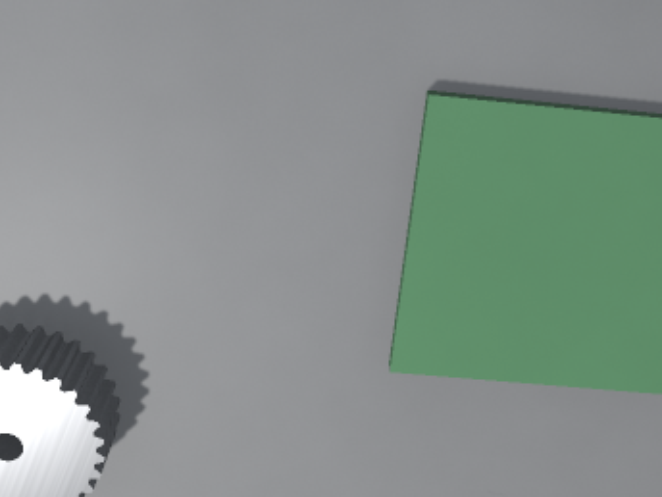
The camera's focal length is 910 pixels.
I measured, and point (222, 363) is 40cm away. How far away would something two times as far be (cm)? 80cm
